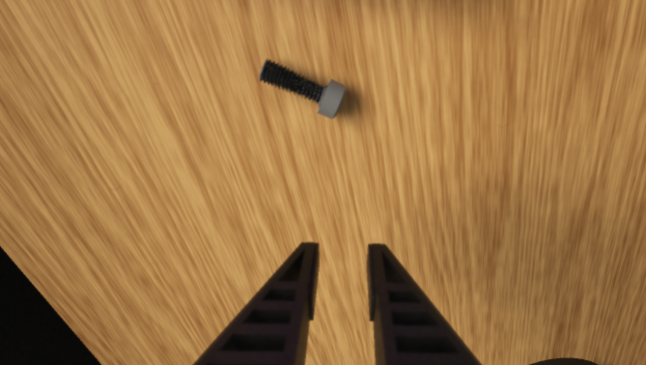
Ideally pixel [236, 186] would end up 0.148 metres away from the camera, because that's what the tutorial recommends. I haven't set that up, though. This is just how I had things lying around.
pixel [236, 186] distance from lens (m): 0.178
